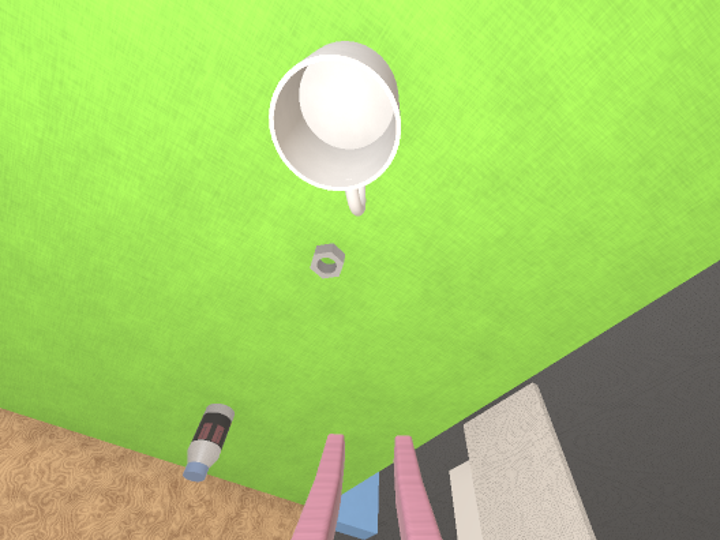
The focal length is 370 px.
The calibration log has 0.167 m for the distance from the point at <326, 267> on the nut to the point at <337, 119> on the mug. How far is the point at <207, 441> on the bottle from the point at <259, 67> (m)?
0.529 m
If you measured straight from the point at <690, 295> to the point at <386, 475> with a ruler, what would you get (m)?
2.117 m
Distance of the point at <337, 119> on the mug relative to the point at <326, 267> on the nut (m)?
0.167 m
